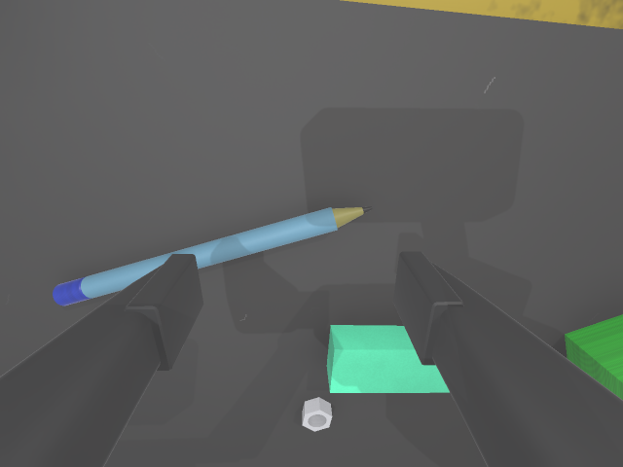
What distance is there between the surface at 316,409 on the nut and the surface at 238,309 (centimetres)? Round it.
8

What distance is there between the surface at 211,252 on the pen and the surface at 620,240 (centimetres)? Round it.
19

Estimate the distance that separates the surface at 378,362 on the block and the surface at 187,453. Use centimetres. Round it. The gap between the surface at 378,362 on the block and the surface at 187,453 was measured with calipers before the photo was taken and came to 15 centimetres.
15

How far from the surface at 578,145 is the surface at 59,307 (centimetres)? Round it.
26

